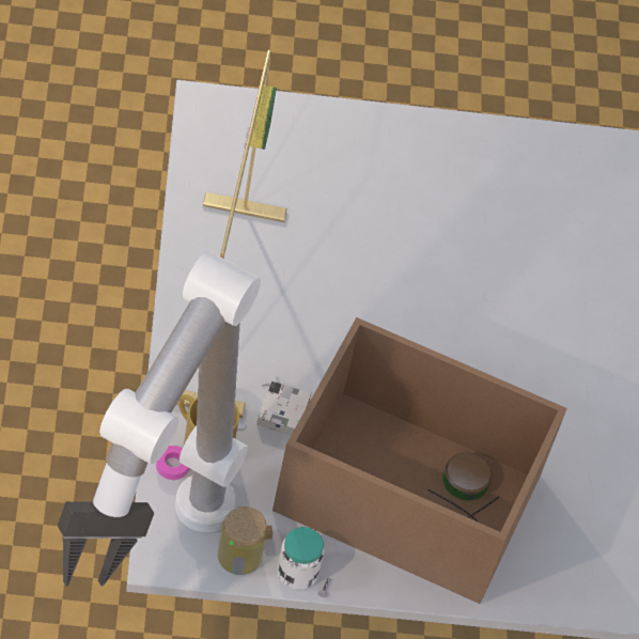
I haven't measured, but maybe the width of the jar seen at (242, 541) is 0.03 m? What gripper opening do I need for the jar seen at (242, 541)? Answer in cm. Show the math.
Distance from the camera ≈ 387.3 cm
Edge pixels: (220, 536), (264, 545)
Span in the image = √((264 − 220)² + (545 − 536)²) = 45 px
Focal length ≈ 2280 px
True span = distance from the camera × span in the image / focal length = 387.3 × 45 / 2280 = 7.6 cm
